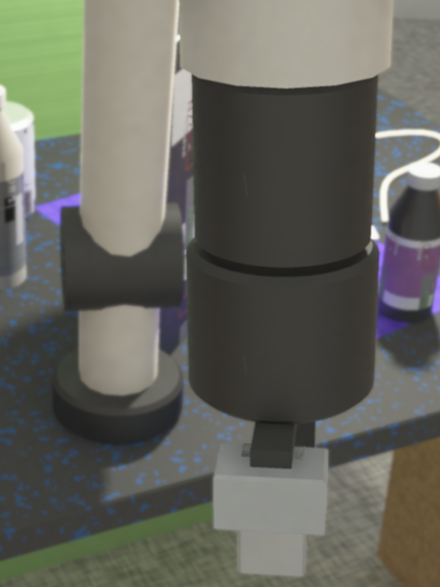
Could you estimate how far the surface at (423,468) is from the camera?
205 cm, roughly.
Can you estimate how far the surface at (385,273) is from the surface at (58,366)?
33 cm
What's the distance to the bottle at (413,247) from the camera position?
Roughly 118 cm from the viewpoint.
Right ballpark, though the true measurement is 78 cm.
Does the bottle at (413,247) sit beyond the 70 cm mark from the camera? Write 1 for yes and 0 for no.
1
